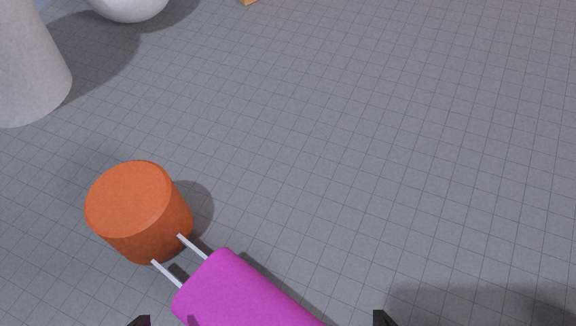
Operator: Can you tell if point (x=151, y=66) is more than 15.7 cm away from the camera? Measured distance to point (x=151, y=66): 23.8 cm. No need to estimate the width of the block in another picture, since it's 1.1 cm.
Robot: Yes
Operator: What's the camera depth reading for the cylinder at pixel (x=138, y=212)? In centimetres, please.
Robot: 14.7 cm
